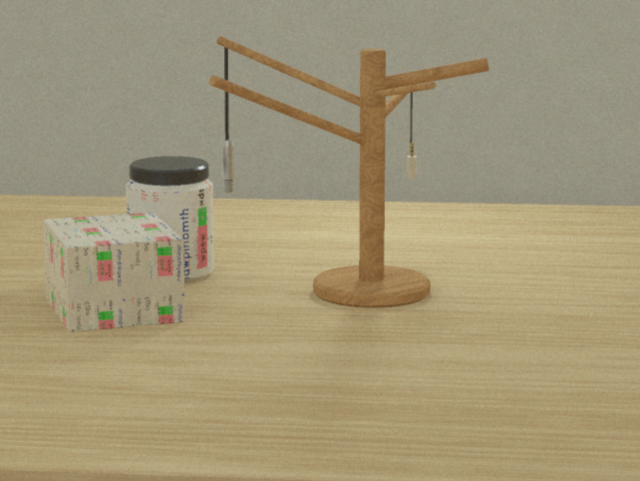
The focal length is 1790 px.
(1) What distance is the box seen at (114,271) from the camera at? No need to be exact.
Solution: Roughly 1.5 metres from the viewpoint.
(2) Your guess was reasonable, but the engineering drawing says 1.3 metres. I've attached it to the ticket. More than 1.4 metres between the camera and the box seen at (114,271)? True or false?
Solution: False
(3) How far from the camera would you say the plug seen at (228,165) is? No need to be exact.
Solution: The camera is 1.5 metres from the plug seen at (228,165).
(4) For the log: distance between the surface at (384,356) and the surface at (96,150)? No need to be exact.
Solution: I get 3.3 metres.
